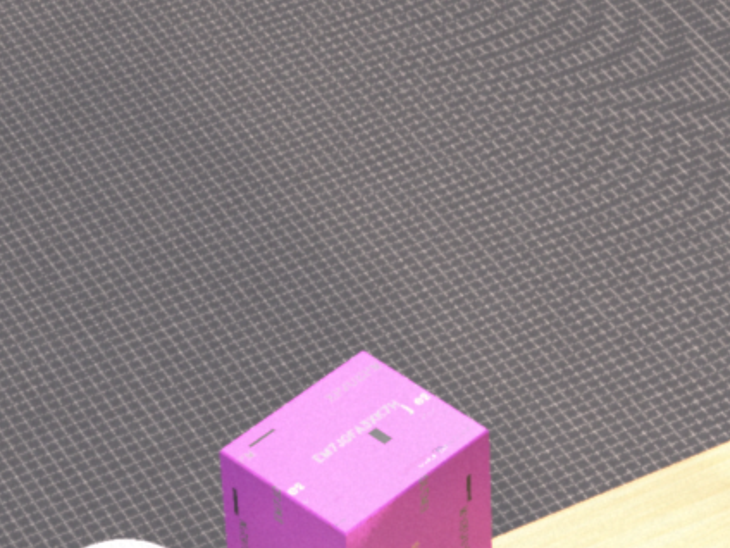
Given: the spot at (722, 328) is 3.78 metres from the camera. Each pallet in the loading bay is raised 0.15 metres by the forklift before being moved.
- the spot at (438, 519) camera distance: 1.86 metres
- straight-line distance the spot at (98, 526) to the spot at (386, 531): 1.81 metres
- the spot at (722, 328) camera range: 3.78 metres
